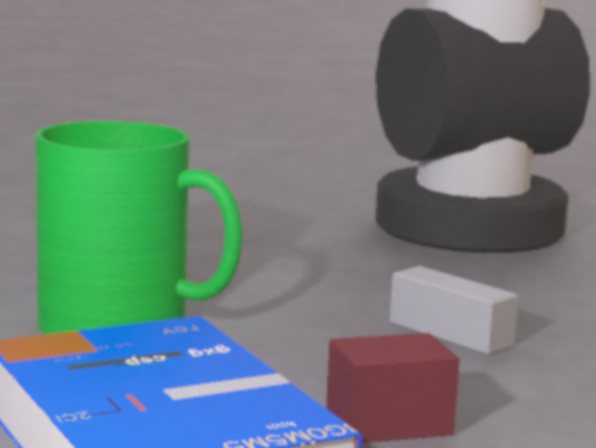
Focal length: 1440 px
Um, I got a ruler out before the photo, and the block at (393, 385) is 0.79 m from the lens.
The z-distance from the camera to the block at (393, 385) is 0.79 m.
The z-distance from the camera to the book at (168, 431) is 0.7 m.
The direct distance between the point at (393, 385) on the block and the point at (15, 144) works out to 0.84 m.
